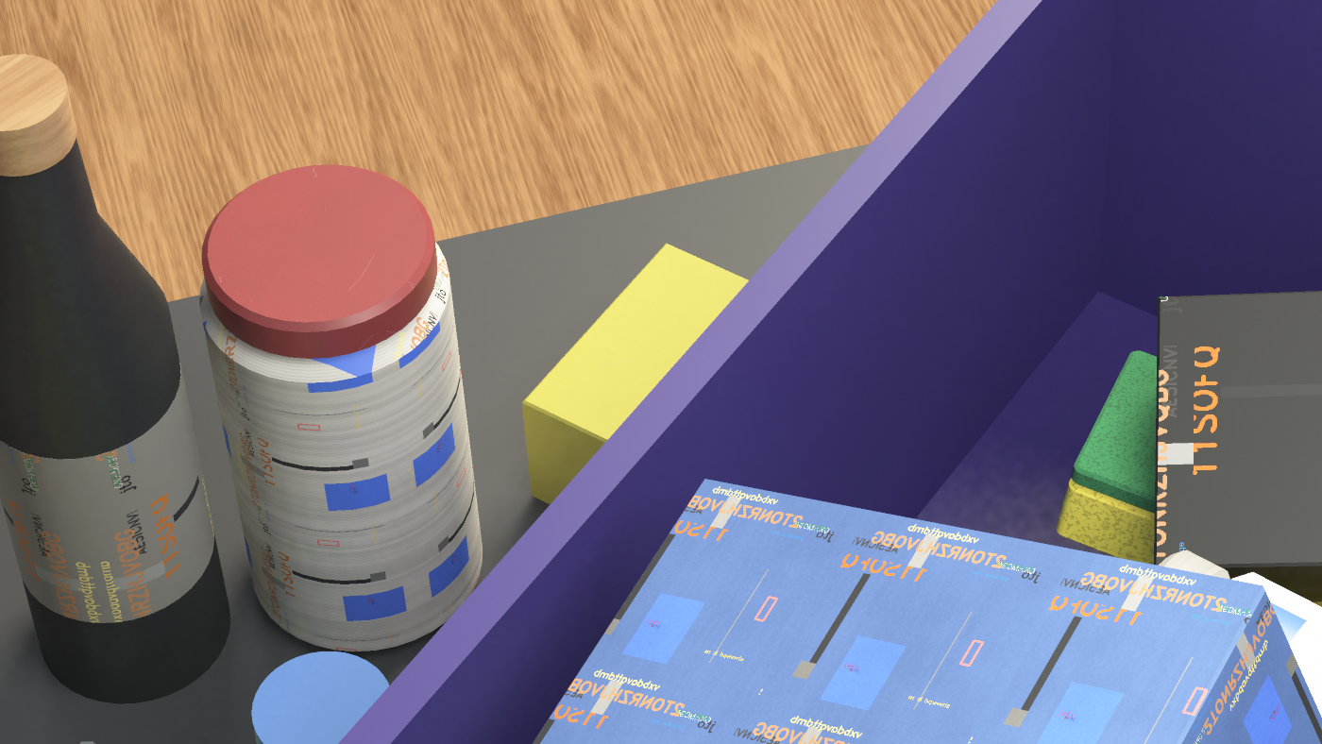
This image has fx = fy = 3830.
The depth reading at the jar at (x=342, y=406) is 1099 mm.
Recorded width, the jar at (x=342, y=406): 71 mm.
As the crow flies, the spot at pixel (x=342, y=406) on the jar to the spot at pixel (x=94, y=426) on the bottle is 70 mm.
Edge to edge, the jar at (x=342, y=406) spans 71 mm.
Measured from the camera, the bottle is 1084 mm away.
